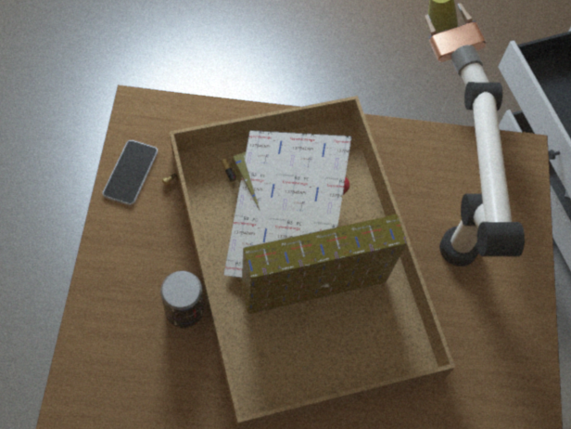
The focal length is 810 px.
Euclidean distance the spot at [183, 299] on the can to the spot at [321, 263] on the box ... 0.8 feet
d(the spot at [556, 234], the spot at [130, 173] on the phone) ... 4.6 feet
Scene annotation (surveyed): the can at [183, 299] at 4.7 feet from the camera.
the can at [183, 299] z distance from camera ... 4.7 feet
